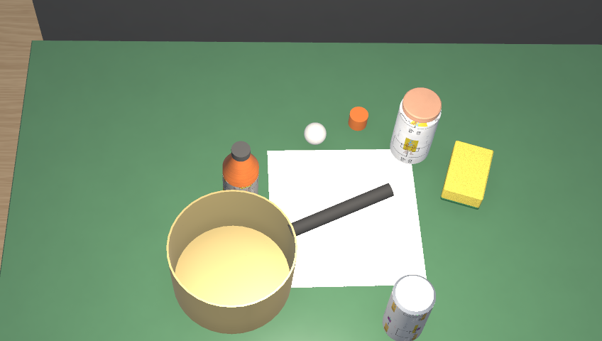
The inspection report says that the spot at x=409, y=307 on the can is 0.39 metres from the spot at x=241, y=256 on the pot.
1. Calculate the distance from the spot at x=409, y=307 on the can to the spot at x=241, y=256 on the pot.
0.39 metres.
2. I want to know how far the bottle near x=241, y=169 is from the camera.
1.88 metres.
